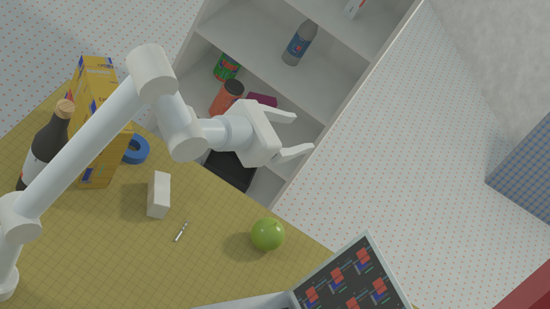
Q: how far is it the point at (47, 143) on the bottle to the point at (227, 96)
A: 1.37 m.
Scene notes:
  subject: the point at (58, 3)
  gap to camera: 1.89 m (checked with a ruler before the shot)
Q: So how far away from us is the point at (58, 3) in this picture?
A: 1.89 m.
